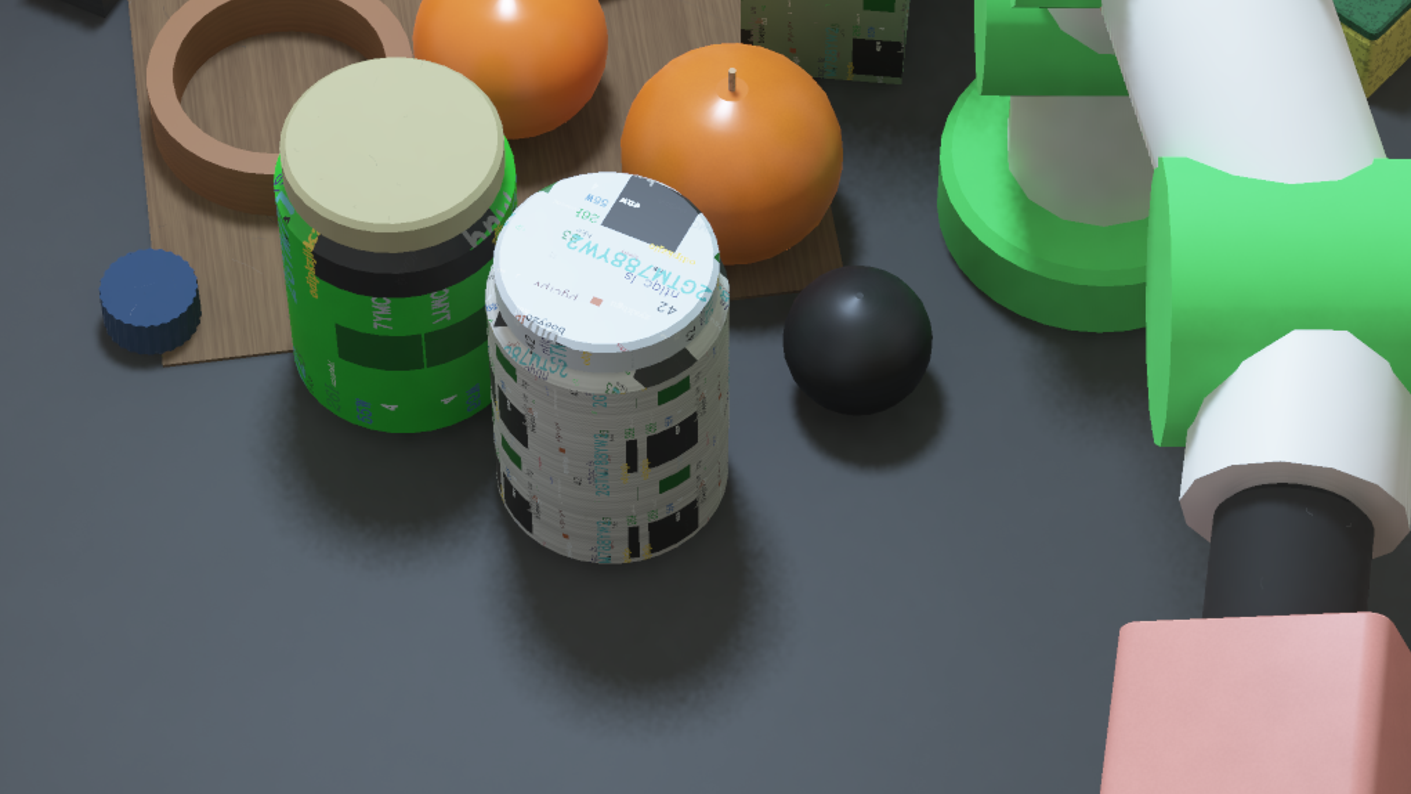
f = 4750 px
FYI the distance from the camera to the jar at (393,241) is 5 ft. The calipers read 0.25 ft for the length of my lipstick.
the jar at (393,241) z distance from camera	5 ft
